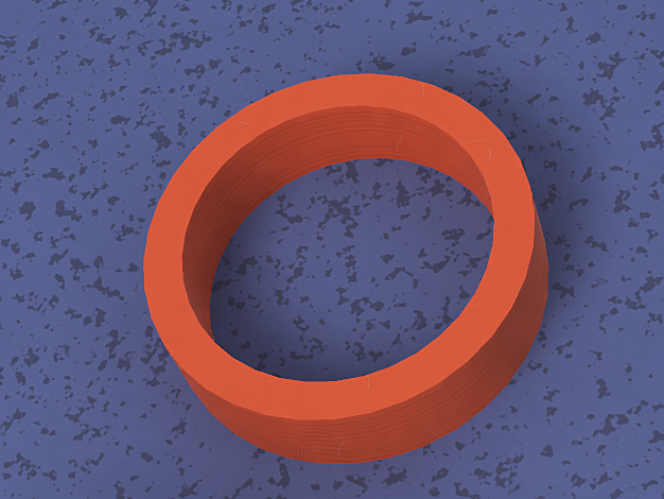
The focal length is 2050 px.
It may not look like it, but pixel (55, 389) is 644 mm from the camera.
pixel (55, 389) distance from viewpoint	644 mm
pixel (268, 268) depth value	649 mm
